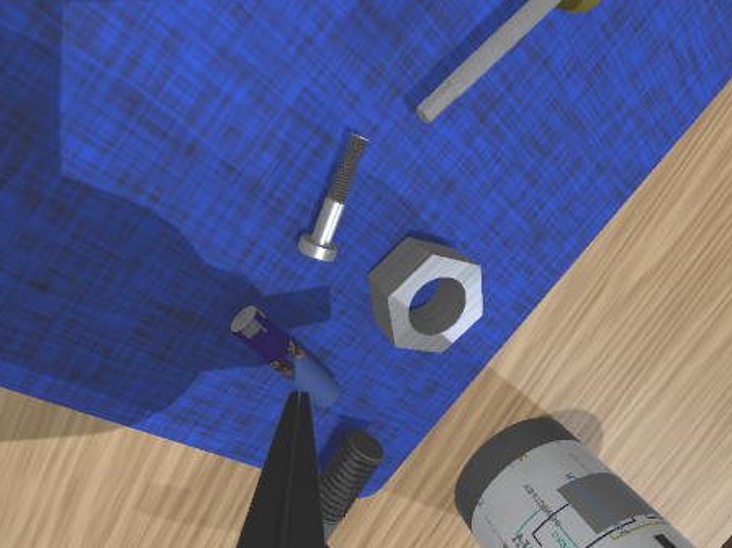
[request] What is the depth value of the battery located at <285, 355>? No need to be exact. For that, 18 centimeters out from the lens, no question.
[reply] 18 centimeters.
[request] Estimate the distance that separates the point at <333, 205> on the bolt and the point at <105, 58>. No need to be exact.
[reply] I get 9 centimeters.
